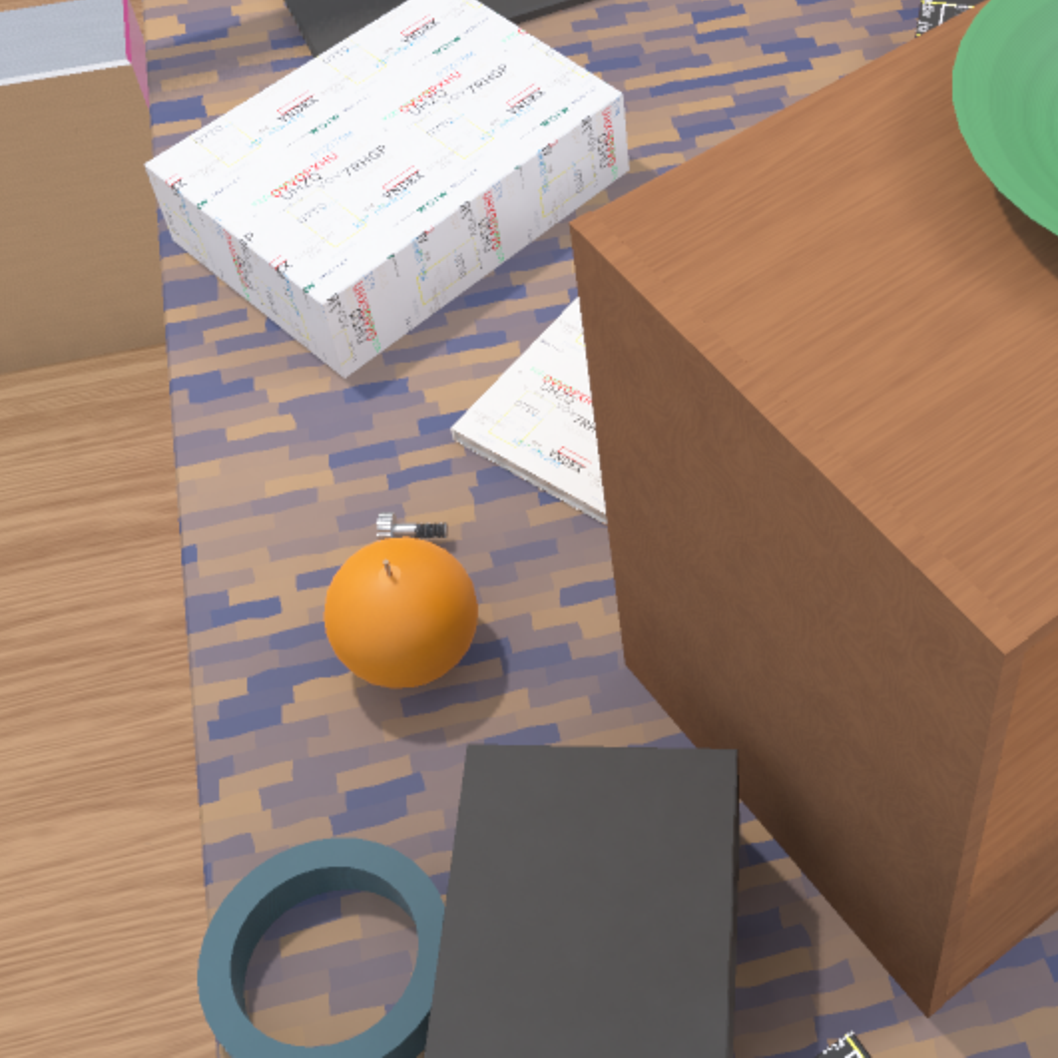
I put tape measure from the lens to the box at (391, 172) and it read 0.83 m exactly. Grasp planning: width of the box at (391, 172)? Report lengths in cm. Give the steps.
Distance from the camera ≈ 83.0 cm (given)
Edge pixels: (228, 283), (549, 48)
Span in the image = √((549 − 228)² + (283 − 48)²) = 398 px
Focal length ≈ 1750 px
Physical span = distance from the camera × span in the image ÷ focal length = 83.0 × 398 ÷ 1750 = 18.9 cm
